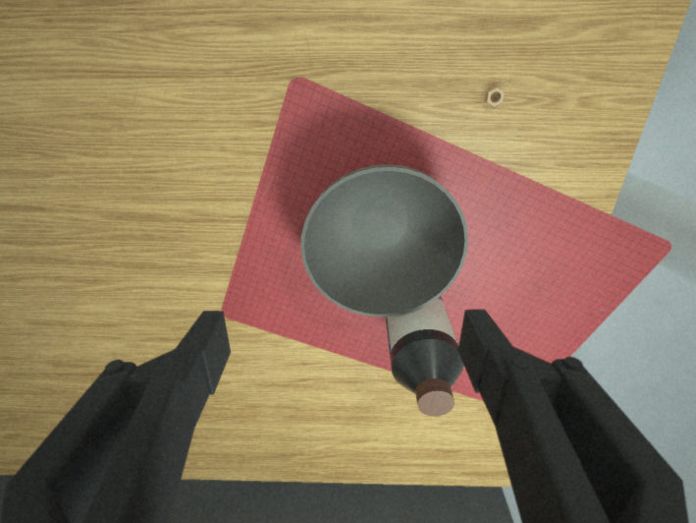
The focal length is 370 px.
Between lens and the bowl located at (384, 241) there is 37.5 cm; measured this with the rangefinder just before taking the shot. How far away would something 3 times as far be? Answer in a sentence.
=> That would be 112.5 cm.
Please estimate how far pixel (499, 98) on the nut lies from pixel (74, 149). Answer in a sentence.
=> Measured point to point, pixel (499, 98) on the nut and pixel (74, 149) are 38.5 cm apart.
